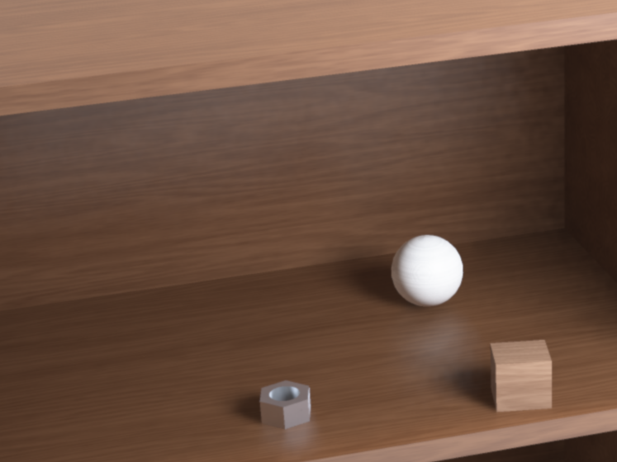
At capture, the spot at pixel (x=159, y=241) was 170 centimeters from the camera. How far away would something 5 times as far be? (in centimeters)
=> 850
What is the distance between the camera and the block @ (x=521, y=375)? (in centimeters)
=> 140.6
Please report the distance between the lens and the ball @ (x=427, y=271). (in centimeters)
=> 158.7
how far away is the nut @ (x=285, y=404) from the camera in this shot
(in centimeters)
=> 141.2
